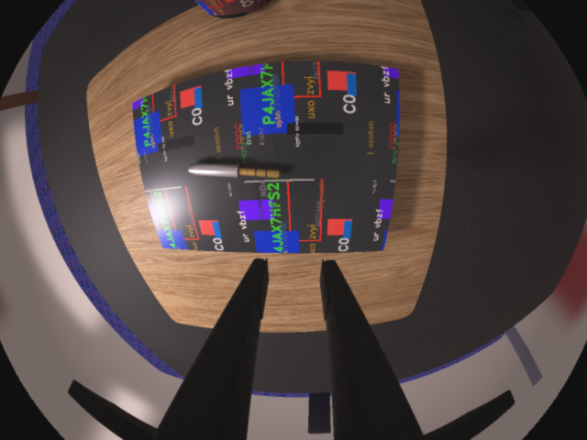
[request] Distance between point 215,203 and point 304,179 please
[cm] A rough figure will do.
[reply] 7 cm
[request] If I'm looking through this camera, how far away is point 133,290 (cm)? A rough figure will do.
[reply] 27 cm
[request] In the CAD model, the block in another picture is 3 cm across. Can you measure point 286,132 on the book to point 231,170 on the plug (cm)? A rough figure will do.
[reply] 5 cm
